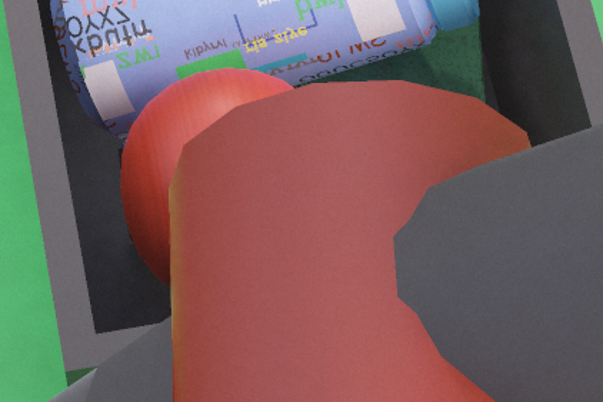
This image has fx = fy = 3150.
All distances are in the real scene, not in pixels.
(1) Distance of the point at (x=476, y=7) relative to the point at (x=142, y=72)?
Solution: 12.3 centimetres
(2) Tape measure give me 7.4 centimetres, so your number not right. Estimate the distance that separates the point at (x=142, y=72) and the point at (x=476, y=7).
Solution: 7.4 centimetres
